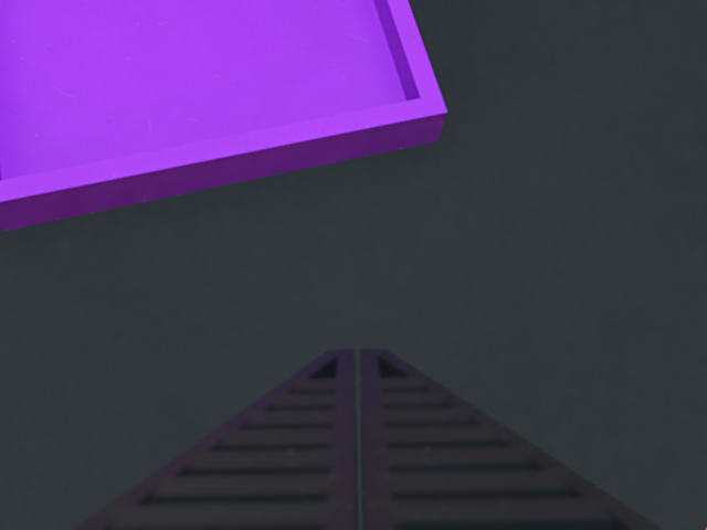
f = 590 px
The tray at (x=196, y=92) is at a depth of 0.19 m.
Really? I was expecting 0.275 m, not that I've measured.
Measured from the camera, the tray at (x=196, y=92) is 0.19 m away.
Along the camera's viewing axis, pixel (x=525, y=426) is 0.163 m out.
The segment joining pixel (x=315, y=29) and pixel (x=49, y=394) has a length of 0.14 m.
